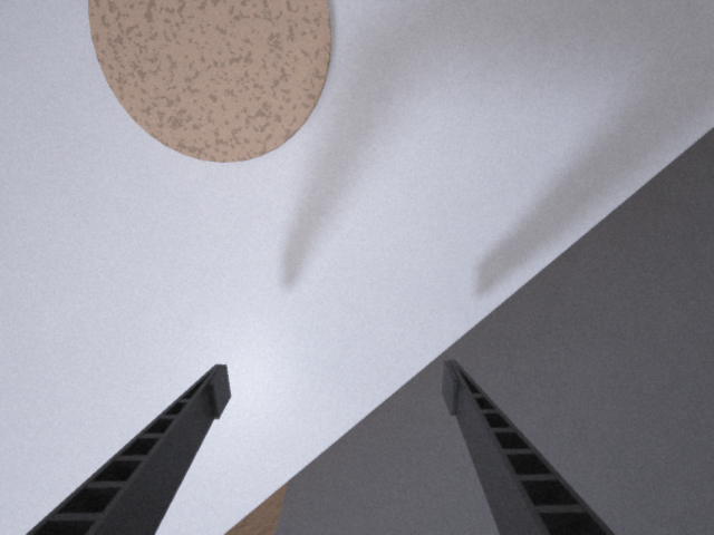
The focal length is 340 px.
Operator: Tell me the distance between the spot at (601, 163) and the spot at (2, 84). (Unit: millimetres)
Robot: 268 millimetres
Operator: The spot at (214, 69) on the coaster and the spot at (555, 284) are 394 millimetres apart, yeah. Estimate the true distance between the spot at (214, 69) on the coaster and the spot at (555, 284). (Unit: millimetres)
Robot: 394 millimetres
